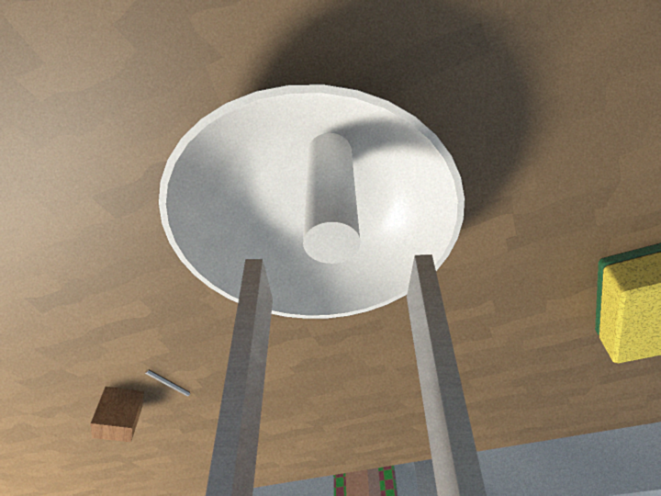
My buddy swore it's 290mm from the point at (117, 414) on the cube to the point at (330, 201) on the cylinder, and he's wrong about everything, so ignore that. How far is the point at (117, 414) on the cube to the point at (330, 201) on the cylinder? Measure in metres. about 0.323 m
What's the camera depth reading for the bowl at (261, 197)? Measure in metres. about 0.219 m
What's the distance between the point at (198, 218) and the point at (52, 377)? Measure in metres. about 0.266 m
